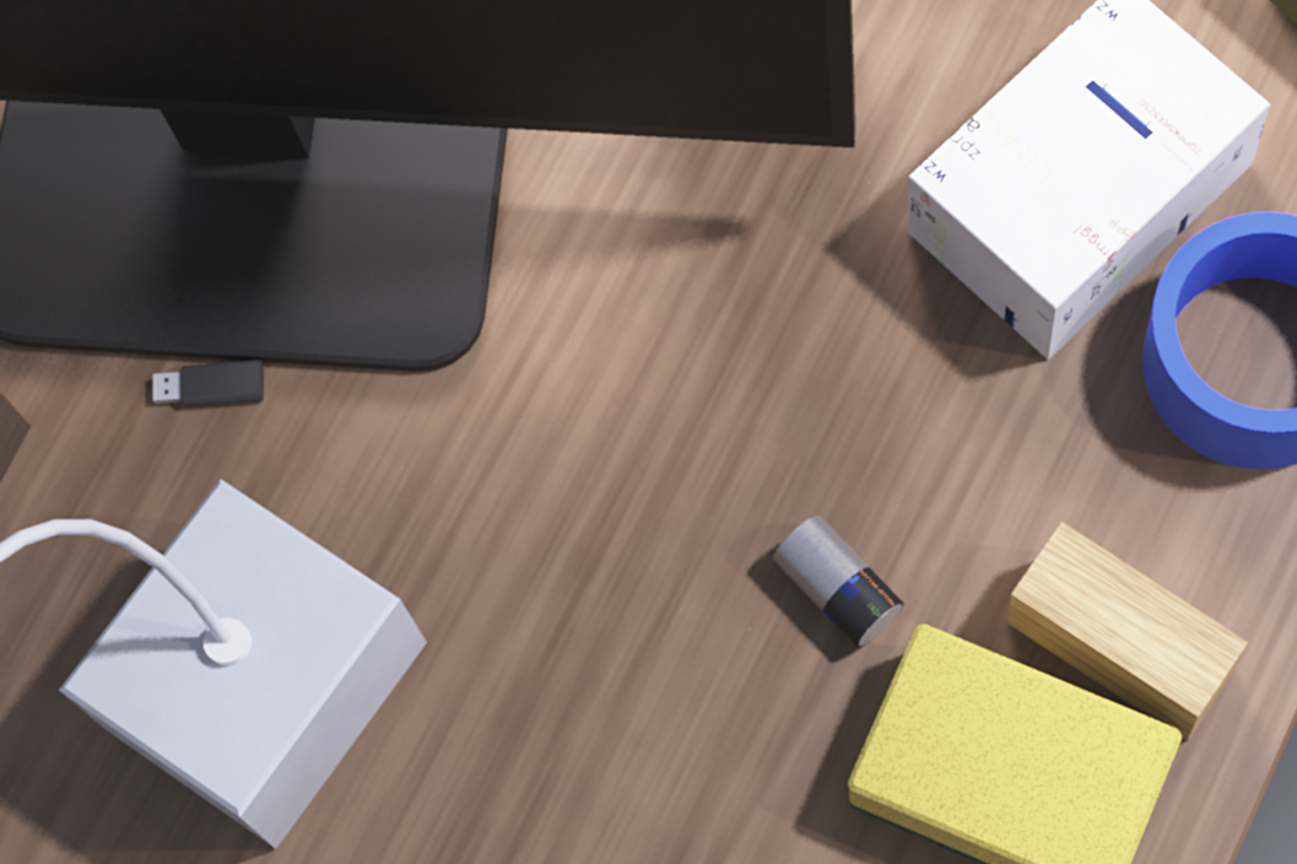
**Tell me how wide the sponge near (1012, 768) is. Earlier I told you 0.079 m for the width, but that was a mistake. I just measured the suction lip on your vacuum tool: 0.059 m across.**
Around 0.076 m, I'd say.

